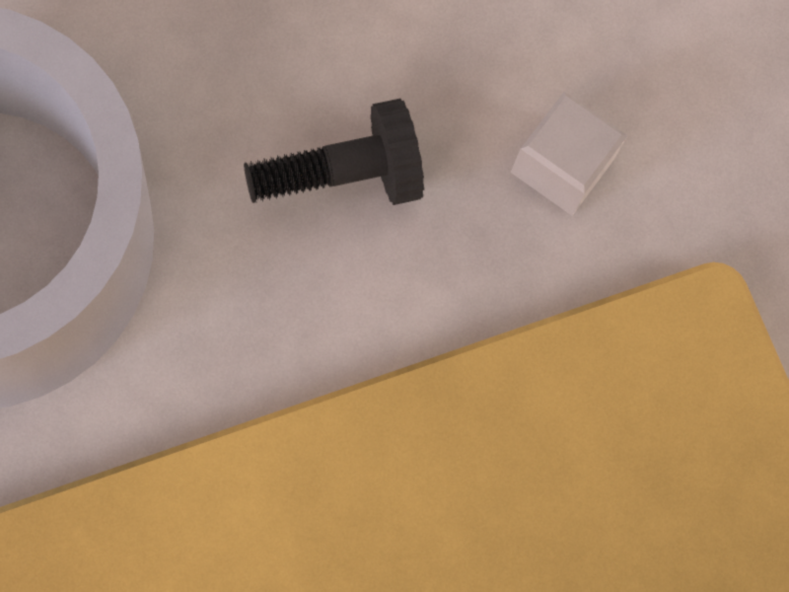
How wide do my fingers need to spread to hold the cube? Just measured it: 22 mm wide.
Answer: 22 mm.
